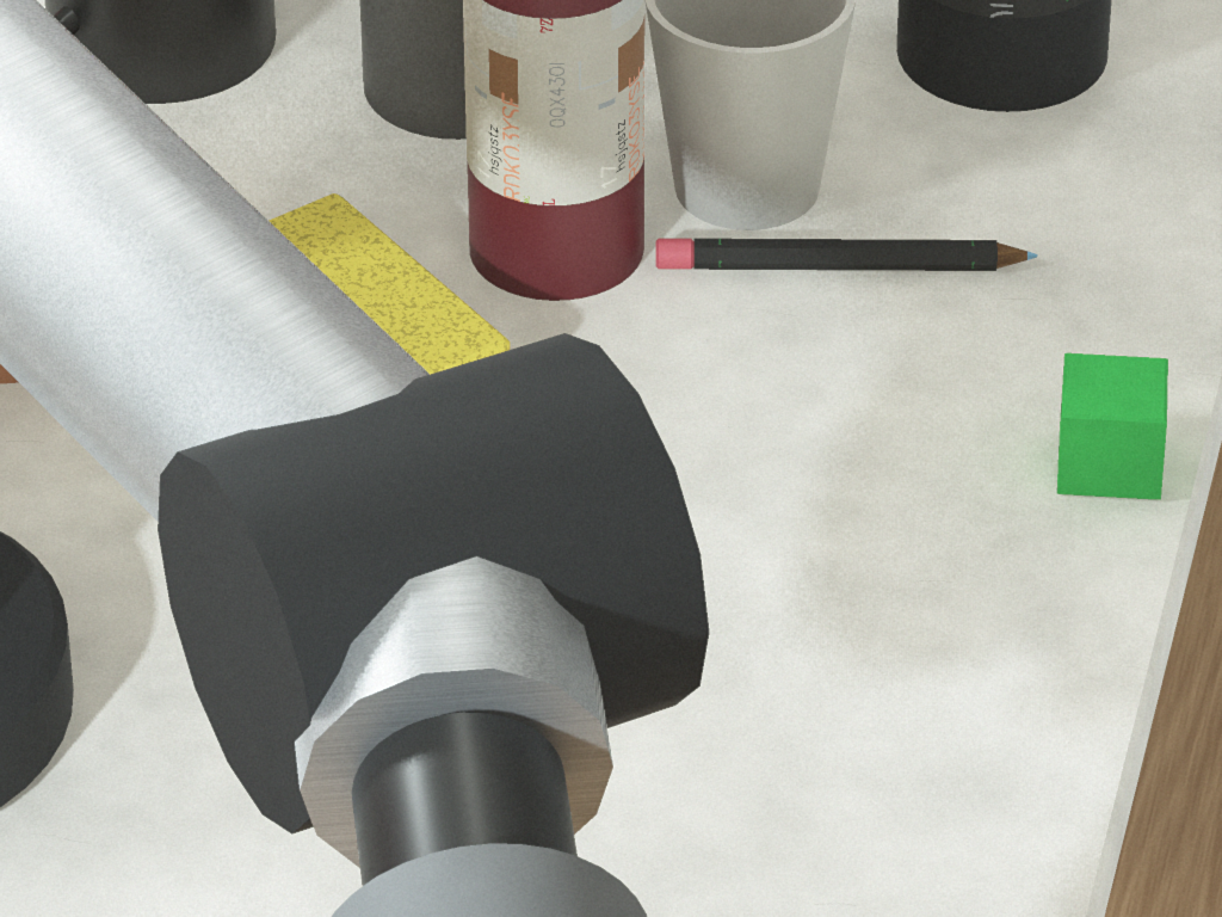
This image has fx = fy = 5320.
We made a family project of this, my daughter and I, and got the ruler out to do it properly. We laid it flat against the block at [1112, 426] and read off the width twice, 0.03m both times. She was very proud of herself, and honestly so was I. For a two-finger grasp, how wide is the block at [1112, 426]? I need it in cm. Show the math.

Actual size ≈ 3.0 cm (from the question)
So the width is 3.0 cm.
